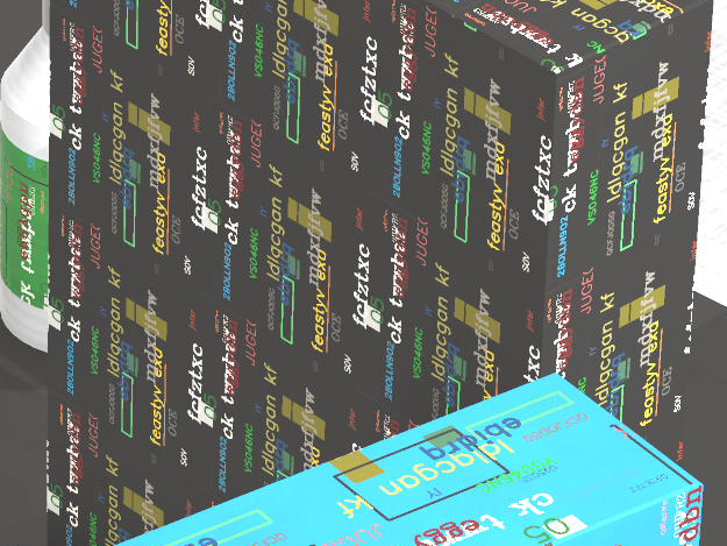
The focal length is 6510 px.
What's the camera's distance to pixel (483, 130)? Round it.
About 1.6 m
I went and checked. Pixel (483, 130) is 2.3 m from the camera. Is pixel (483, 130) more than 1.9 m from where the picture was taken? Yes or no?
Yes
